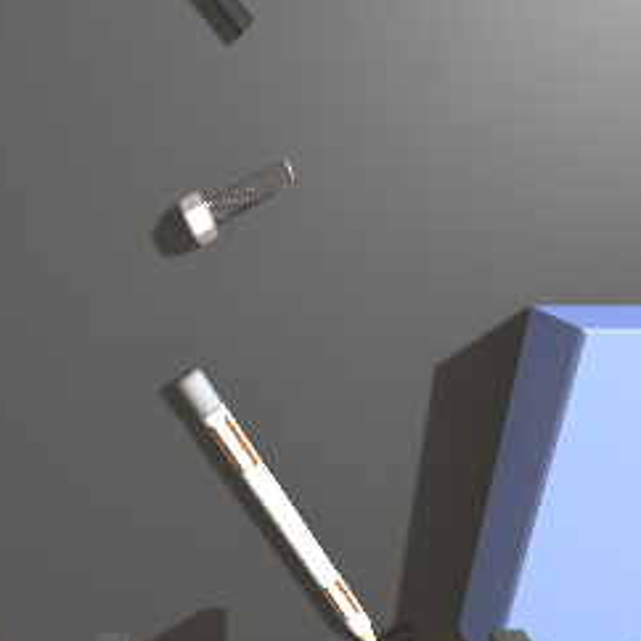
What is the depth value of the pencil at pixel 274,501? 0.171 m
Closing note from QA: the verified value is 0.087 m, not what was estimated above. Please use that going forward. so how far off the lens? 0.087 m
